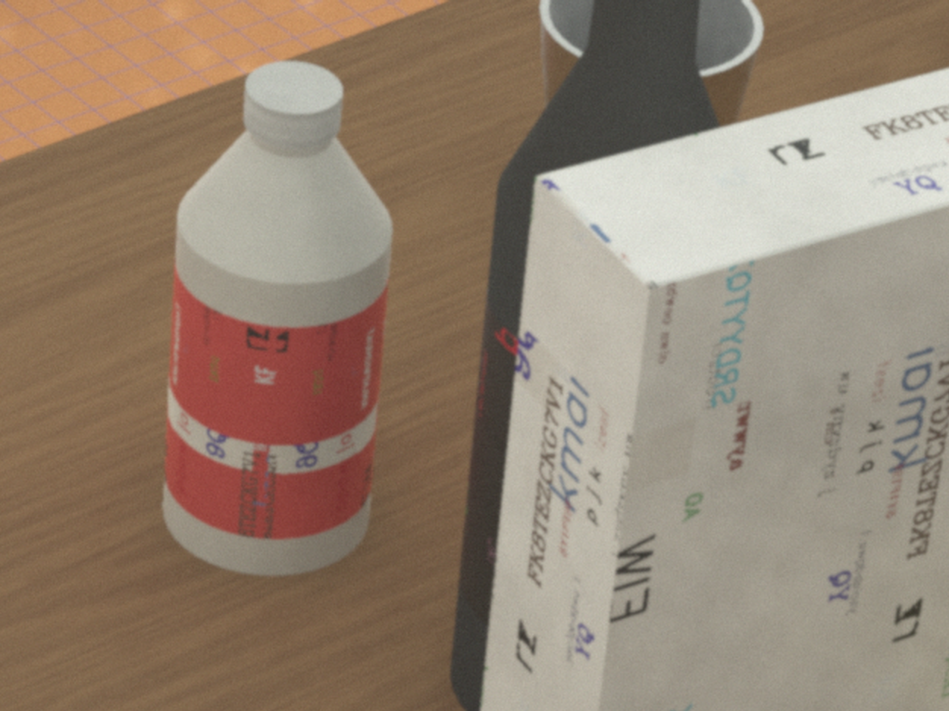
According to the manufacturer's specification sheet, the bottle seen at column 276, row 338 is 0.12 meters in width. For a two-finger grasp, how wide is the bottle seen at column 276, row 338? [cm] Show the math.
Actual size ≈ 12.0 cm (as stated)
So the width is 12.0 cm.
